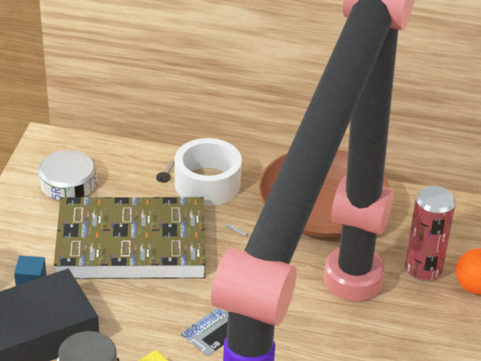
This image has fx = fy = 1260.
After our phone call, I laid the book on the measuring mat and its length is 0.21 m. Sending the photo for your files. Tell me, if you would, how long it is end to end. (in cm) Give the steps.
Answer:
Real size = 21.0 cm (as stated)
No estimate is needed, so the answer is 21.0 cm.
